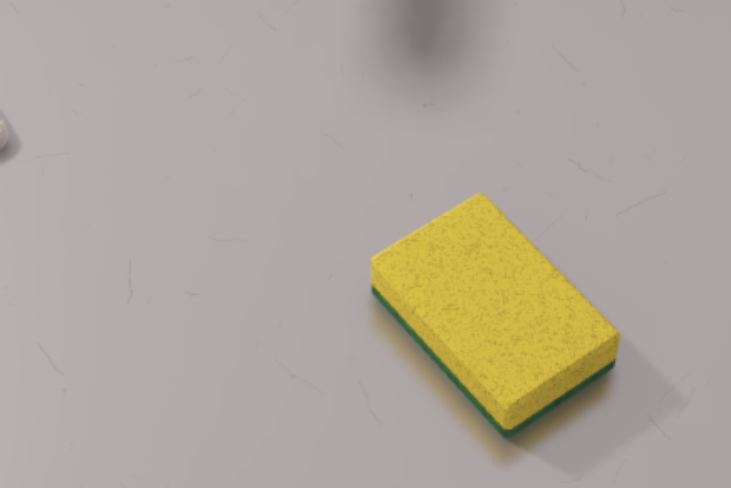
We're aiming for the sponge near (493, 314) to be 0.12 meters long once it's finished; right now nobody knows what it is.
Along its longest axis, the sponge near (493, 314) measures 0.095 meters.
